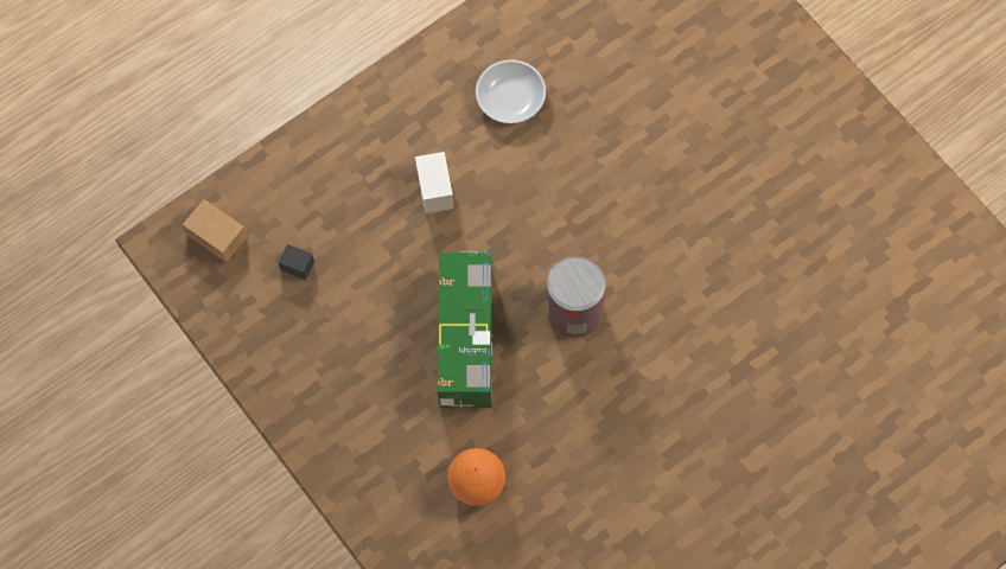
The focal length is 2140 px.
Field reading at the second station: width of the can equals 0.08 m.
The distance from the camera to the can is 3.01 m.
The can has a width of 0.08 m.
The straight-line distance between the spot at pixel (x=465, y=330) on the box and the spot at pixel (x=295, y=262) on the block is 0.28 m.
